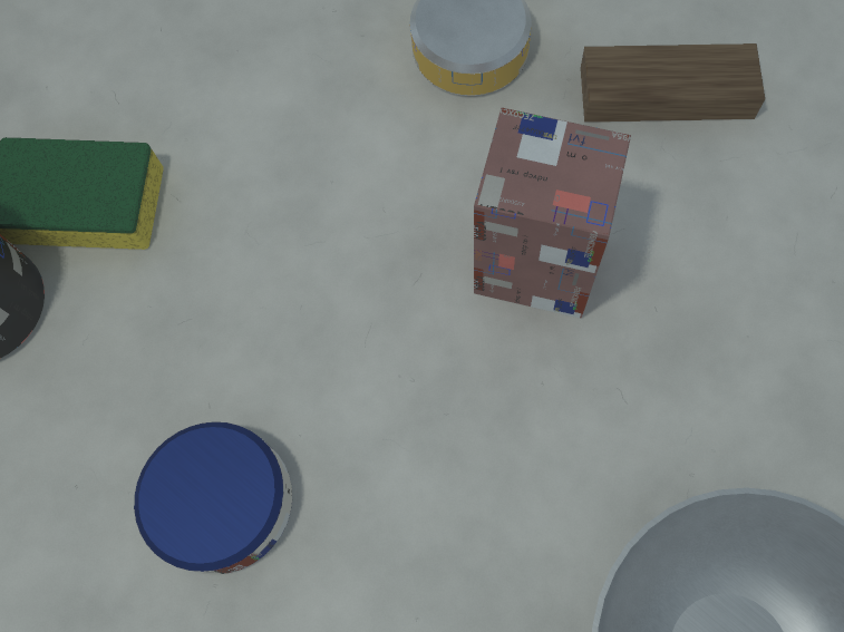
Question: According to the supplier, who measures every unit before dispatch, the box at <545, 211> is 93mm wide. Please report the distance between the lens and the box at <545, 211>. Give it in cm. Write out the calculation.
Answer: Physical size = 9.3 cm (your figure)
Endpoints: (476, 196), (610, 227)
Size in the image = sqrt((610 - 476)**2 + (227 - 196)**2) = 138 px
Focal length ~ 870 px
Depth = focal length * physical size / size in the image = 870 * 9.3 / 138 = 58.6 cm
